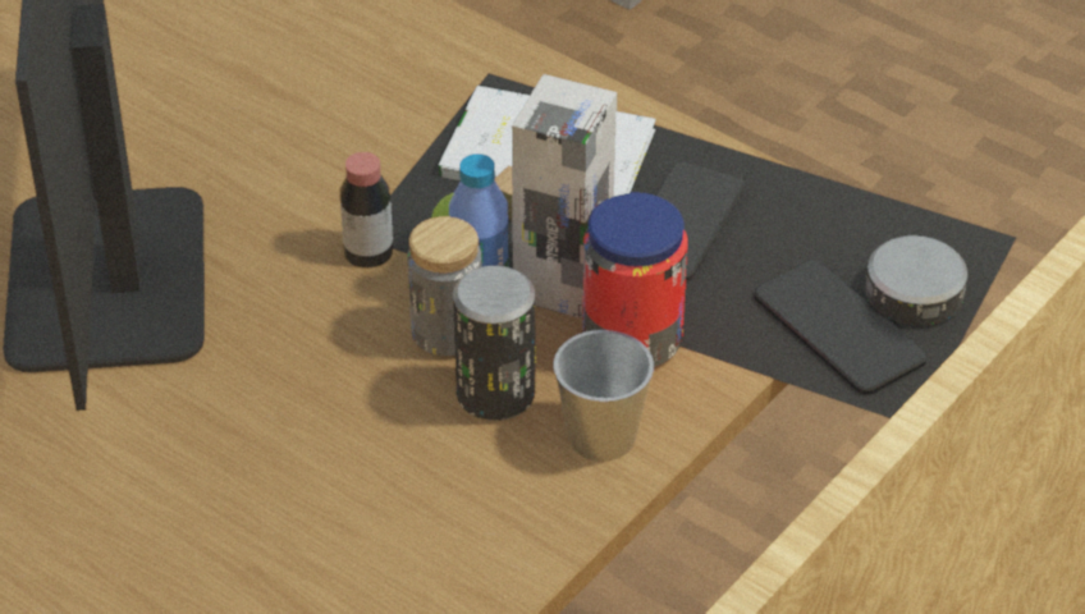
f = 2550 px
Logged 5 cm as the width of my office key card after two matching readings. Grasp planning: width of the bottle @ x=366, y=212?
Something like 4 cm.
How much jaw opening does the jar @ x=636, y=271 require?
Roughly 8 cm.
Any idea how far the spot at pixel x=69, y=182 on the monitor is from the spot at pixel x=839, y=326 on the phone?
Roughly 67 cm in a straight line.
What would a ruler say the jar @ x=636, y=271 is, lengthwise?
I'd put the jar @ x=636, y=271 at 12 cm.
